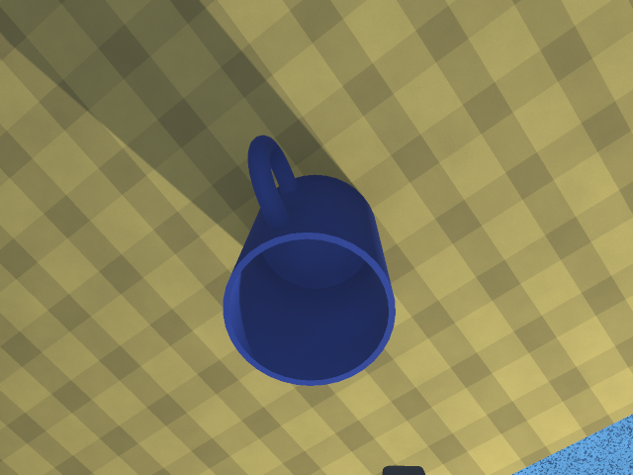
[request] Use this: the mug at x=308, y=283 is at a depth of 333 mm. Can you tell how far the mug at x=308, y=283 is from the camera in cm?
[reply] I'll go with the given 33.3 centimetres.
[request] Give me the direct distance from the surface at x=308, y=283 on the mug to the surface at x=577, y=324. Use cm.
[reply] 18 centimetres
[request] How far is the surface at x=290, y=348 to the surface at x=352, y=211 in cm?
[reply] 7.7 centimetres
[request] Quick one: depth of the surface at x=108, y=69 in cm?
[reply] It's 29.4 centimetres away.
